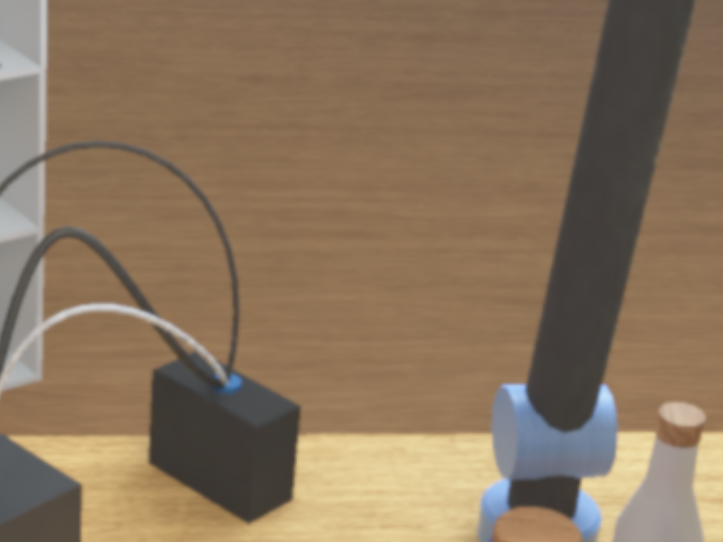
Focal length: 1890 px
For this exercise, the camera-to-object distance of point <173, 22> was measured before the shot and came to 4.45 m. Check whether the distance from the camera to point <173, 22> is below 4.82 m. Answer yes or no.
yes
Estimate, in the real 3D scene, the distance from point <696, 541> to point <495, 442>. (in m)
0.25 m
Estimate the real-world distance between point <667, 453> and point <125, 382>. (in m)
1.78 m
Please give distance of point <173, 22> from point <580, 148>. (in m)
3.22 m
